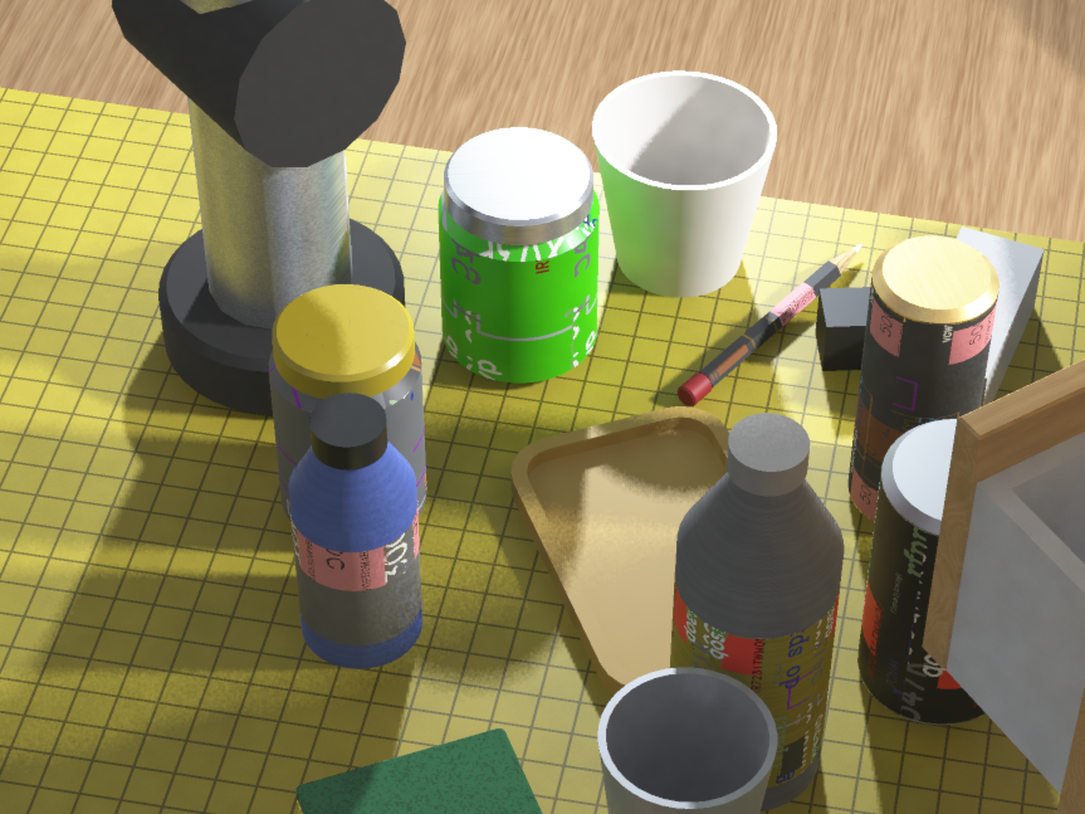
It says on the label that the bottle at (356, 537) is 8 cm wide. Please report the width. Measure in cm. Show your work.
Actual size ≈ 8.0 cm (your figure)
So the width is 8.0 cm.
